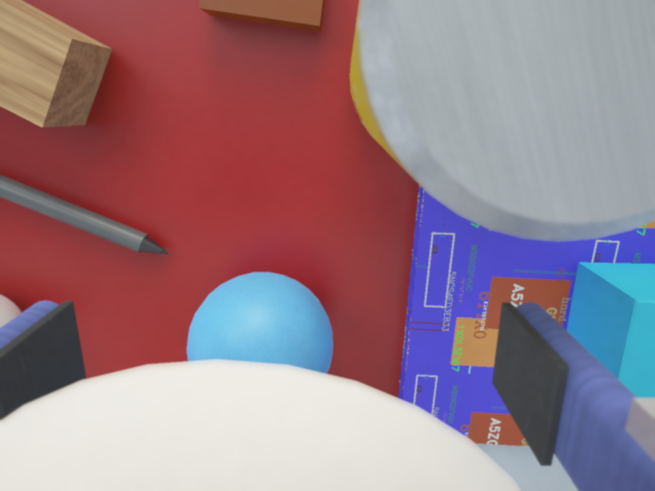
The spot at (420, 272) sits 0.19 meters from the camera.
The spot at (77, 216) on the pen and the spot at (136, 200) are 0.024 meters apart.
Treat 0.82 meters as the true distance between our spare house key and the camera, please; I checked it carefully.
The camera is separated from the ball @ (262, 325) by 0.157 meters.
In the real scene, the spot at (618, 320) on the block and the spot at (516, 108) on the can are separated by 0.126 meters, point to point.
